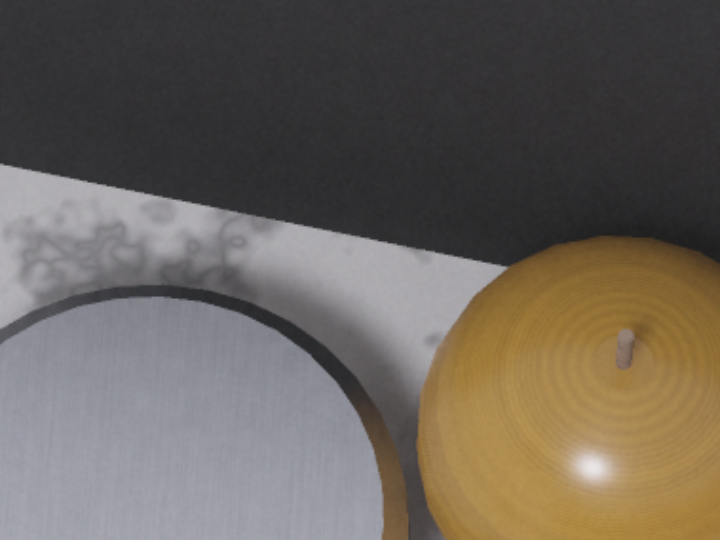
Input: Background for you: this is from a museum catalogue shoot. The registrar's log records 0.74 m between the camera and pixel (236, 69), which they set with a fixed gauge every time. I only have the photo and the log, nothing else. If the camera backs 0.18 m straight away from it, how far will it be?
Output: Going by the figure you gave, it's 0.92 m.
